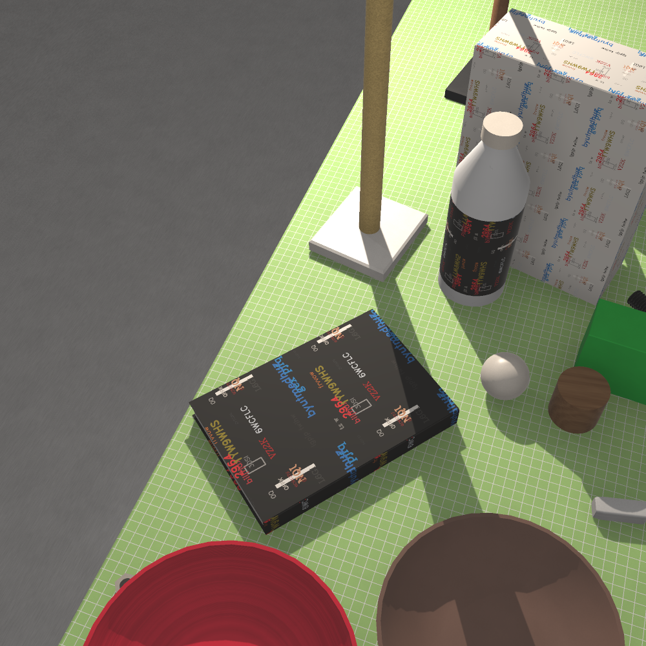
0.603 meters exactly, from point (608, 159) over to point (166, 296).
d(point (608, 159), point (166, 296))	0.603 meters
